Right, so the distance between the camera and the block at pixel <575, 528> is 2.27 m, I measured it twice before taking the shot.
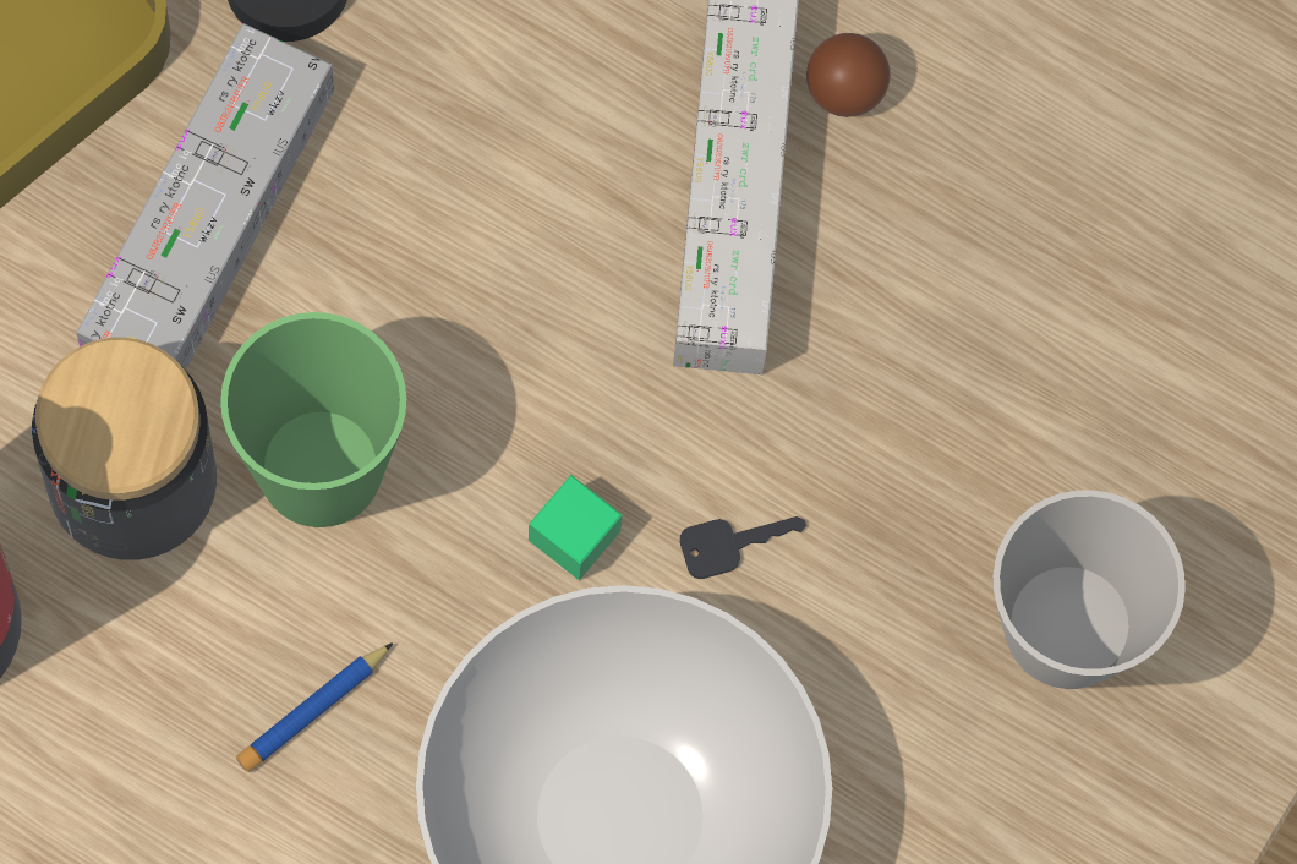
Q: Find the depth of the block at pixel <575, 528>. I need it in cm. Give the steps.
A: Depth ~ 227.0 cm (from the question)
Answer: 227.0 cm
